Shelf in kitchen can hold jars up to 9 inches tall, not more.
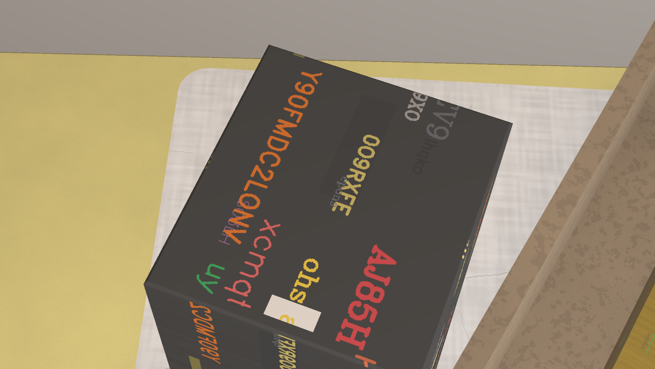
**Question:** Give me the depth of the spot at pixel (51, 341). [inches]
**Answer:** 18.1 inches

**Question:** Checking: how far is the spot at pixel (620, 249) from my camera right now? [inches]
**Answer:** 19.1 inches

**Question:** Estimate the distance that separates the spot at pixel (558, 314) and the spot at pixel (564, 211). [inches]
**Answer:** 4.7 inches

